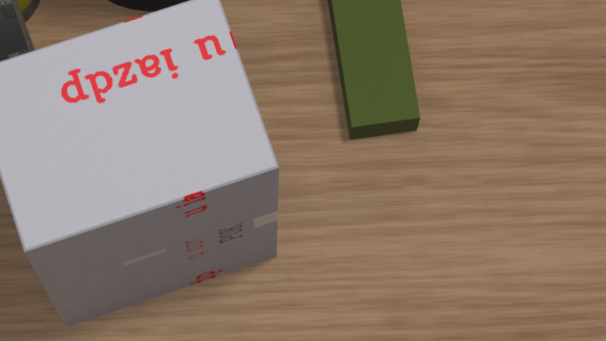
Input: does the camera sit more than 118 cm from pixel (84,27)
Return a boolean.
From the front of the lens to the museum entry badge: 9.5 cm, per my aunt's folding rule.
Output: False
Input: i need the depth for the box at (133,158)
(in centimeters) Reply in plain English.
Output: About 72.4 cm from the camera.
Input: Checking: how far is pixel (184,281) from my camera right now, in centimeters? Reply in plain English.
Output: Somewhere near 86.2 cm.
